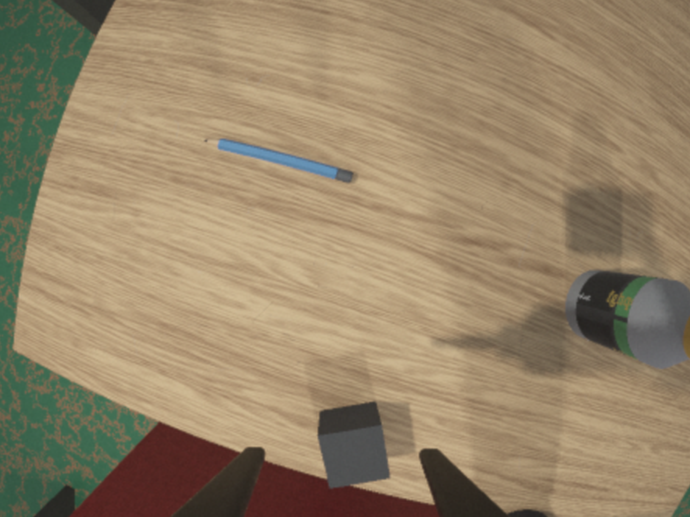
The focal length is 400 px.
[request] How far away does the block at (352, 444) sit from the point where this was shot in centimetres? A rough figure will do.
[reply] 23cm
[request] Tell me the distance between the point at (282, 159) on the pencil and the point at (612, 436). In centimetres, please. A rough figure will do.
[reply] 35cm
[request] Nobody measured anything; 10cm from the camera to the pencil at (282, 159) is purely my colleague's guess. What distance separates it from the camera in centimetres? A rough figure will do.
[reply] 26cm
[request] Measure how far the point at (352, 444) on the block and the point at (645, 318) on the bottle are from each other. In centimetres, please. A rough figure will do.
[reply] 19cm
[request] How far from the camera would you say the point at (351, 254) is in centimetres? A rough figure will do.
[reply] 27cm
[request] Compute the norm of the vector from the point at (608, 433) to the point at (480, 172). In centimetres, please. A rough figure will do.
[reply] 25cm
